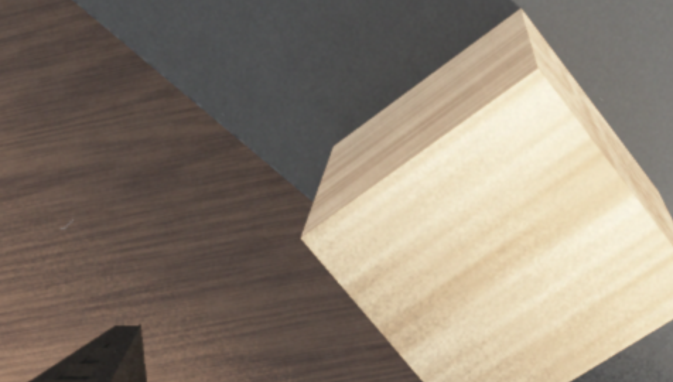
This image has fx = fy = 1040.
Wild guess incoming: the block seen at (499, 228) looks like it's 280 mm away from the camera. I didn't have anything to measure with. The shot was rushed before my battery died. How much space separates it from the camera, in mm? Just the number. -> 174
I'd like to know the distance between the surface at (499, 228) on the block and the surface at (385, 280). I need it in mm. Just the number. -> 22
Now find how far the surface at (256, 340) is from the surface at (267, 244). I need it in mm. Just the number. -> 32
